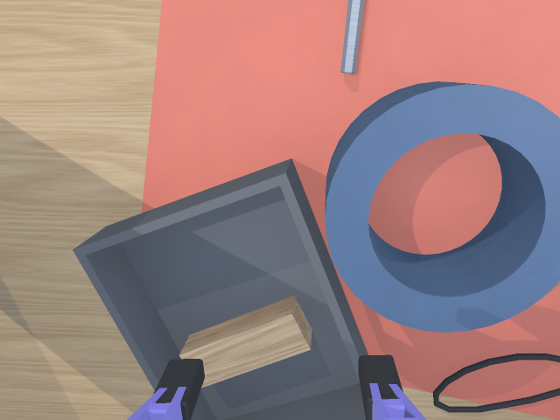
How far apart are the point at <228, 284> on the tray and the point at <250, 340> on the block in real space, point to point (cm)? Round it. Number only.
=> 4
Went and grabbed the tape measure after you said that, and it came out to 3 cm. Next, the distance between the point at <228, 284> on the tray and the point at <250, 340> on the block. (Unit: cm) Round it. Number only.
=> 3
